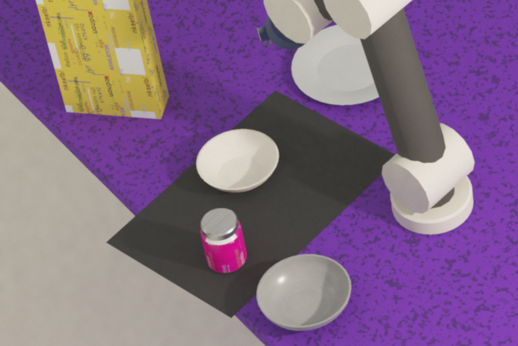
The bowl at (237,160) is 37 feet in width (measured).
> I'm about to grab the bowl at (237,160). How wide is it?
Roughly 0.4 feet. The 37 feet figure must have the wrong number or unit.
